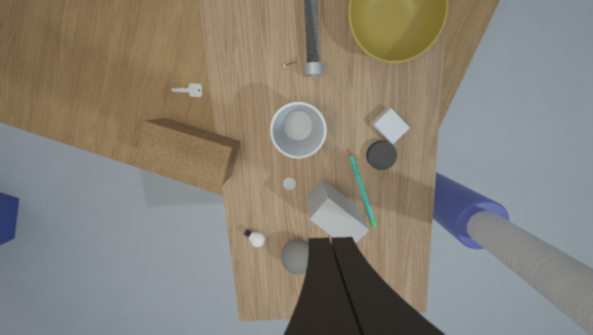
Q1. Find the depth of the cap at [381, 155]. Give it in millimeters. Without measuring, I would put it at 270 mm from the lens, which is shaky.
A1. 428 mm.

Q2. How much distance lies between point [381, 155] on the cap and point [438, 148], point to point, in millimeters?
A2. 761 mm.

